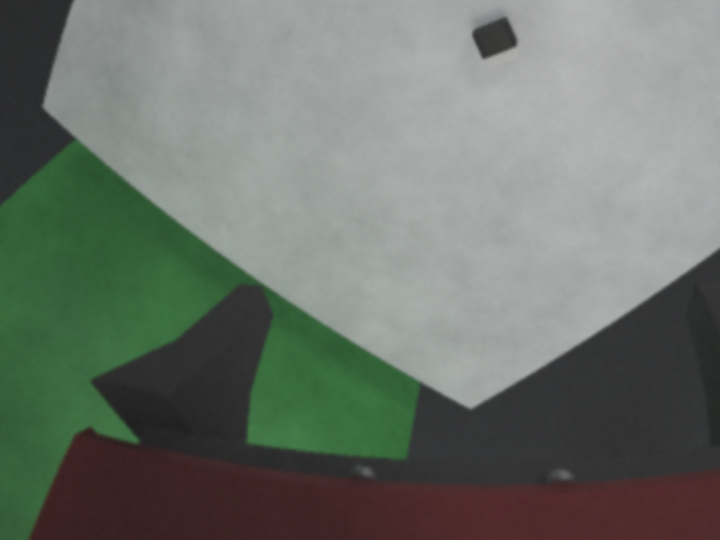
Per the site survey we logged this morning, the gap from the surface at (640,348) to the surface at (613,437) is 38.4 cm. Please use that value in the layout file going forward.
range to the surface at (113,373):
8.5 cm
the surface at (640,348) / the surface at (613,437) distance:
38.4 cm
